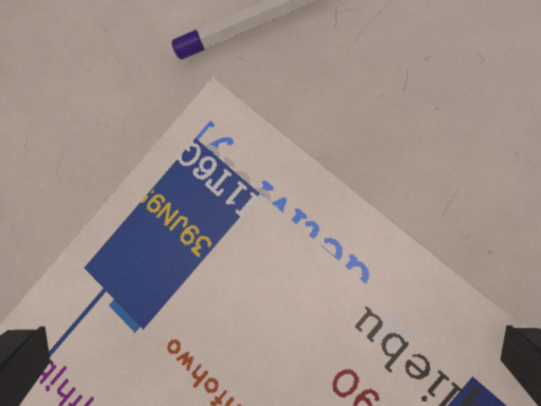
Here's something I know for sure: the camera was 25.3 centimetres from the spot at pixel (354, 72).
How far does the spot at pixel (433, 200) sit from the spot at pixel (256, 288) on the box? Straight line: 12.6 centimetres.
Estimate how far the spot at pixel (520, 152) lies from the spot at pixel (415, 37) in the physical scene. Straight line: 8.4 centimetres.
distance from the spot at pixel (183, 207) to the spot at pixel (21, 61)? I get 21 centimetres.
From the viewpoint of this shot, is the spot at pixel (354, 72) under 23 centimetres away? no
